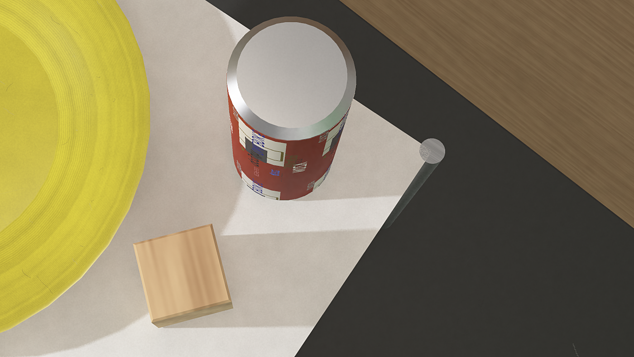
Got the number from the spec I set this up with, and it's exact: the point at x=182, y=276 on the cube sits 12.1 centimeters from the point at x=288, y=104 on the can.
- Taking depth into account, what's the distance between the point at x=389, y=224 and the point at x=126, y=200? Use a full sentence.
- The 3D distance between the point at x=389, y=224 and the point at x=126, y=200 comes to 27.5 centimeters.
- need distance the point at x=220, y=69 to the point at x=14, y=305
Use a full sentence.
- The 3D distance between the point at x=220, y=69 and the point at x=14, y=305 comes to 16.3 centimeters.
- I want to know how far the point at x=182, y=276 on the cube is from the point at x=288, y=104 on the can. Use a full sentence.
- The straight-line distance between the point at x=182, y=276 on the cube and the point at x=288, y=104 on the can is 12.1 centimeters.
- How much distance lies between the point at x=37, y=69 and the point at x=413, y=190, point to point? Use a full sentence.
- The Euclidean distance from the point at x=37, y=69 to the point at x=413, y=190 measures 23 centimeters.
